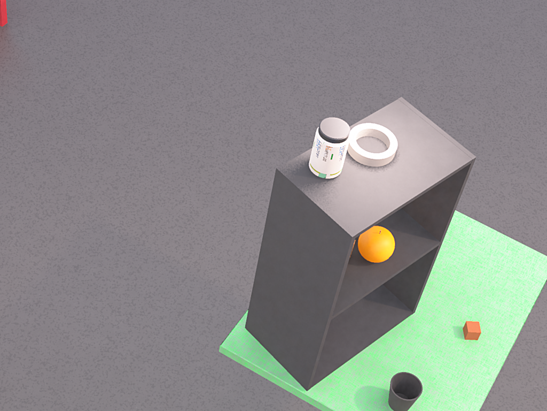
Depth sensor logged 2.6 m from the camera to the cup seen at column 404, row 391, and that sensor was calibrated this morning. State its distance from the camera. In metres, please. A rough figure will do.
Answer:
2.6 m
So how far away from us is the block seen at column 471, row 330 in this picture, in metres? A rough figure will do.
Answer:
2.7 m
